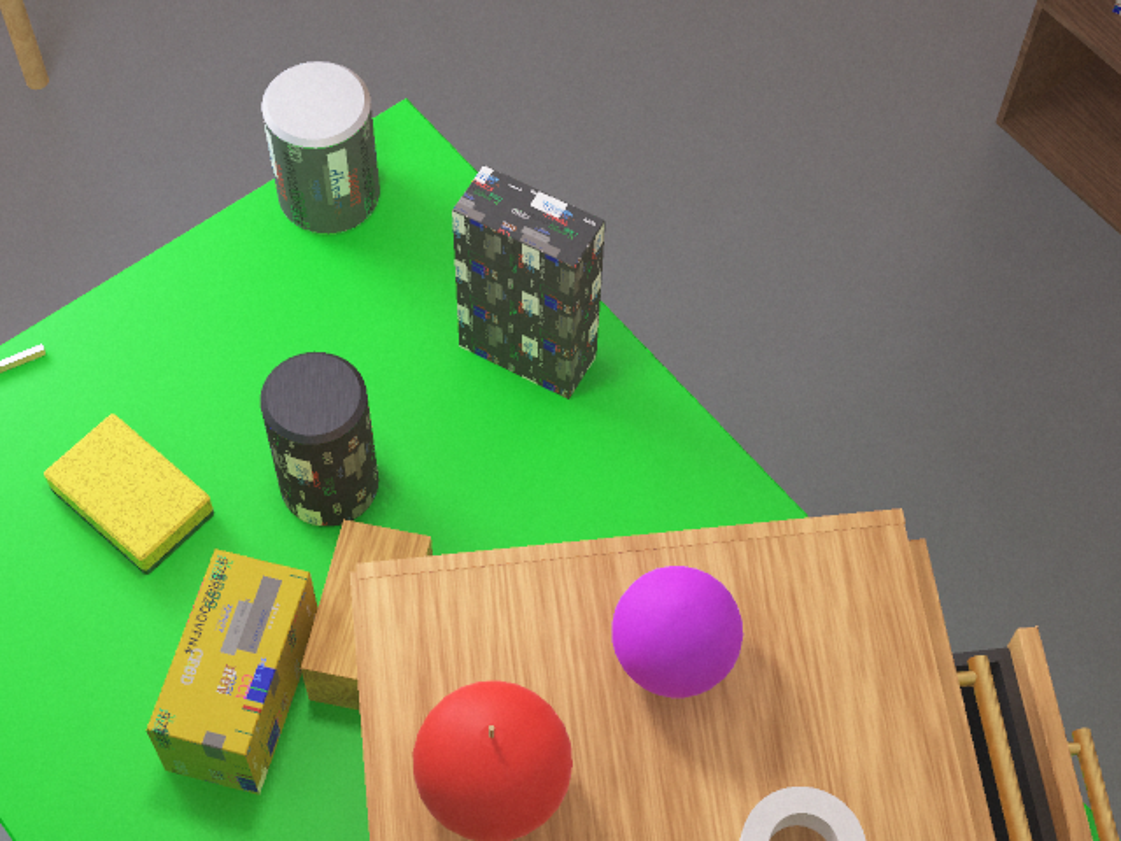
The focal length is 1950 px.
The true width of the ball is 60 mm.
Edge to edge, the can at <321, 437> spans 64 mm.
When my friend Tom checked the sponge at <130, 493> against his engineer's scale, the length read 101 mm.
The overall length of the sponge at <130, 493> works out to 101 mm.
